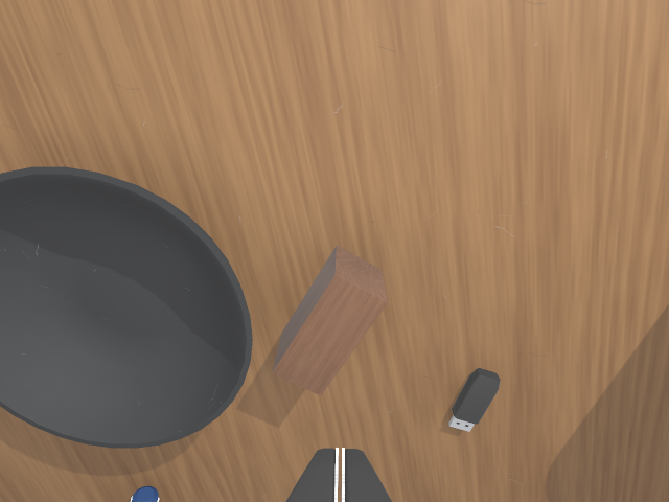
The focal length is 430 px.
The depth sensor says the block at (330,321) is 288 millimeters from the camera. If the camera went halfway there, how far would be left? 144 millimeters.
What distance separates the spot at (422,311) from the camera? 342 millimeters.
